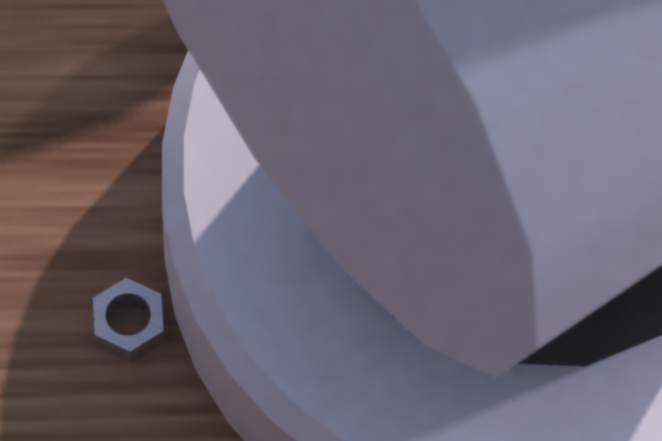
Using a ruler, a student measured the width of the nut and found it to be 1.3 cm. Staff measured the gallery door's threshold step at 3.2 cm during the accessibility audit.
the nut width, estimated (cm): 1.3
